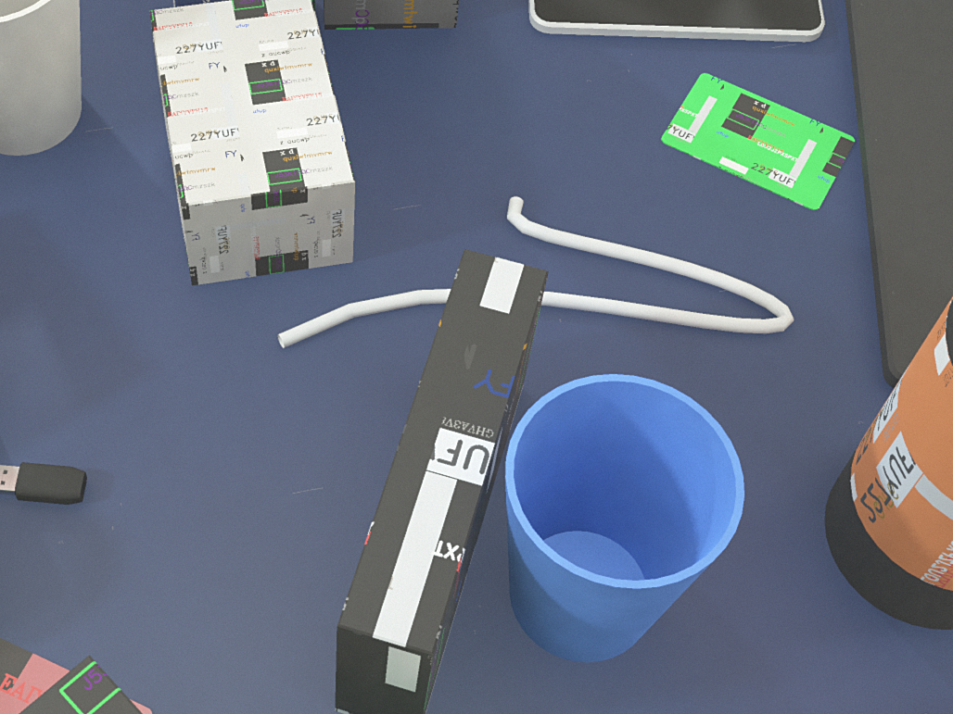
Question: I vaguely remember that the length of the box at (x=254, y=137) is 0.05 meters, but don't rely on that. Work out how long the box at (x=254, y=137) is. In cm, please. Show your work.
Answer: Distance from the camera ≈ 74.3 cm
Edges: (236, 0), (279, 272)
Apparent size = √((279 − 236)² + (272 − 0)²) = 275 px
Focal length ≈ 1550 px
Physical size = distance from the camera × apparent size / focal length = 74.3 × 275 / 1550 = 13.2 cm
